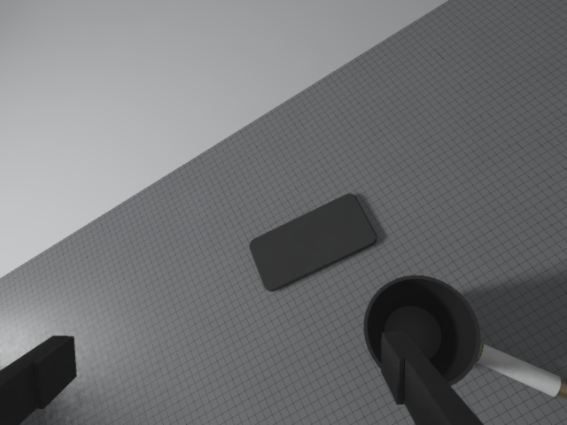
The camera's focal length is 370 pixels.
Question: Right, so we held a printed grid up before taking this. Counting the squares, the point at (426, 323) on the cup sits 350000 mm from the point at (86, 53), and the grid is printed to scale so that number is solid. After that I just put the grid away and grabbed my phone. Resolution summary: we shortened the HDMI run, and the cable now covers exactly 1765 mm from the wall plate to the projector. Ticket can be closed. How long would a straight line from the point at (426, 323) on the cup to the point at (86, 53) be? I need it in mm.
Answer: Roughly 2175 mm. The 350000 mm figure must have the wrong number or unit.

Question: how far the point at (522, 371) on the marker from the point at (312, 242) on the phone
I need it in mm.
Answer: ~237 mm

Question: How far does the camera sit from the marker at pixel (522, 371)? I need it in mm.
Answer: ~340 mm

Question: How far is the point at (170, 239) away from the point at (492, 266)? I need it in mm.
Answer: ~389 mm

